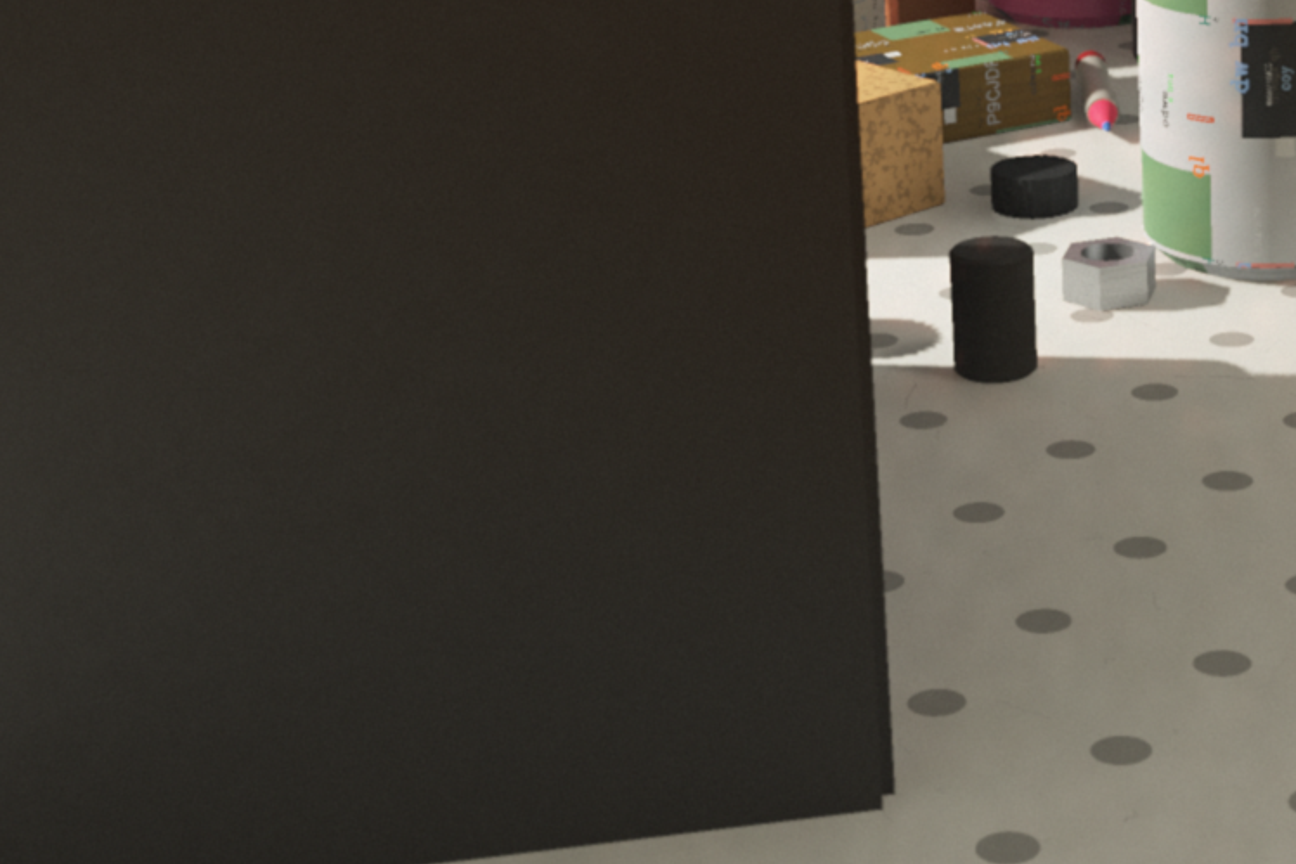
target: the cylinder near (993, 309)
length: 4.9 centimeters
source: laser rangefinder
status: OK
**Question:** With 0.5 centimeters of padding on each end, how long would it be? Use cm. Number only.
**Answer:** 5.9

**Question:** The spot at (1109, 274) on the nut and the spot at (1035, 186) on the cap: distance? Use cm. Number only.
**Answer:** 11

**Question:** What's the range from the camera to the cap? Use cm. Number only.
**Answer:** 117.2

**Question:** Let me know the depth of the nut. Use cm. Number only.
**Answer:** 106.8

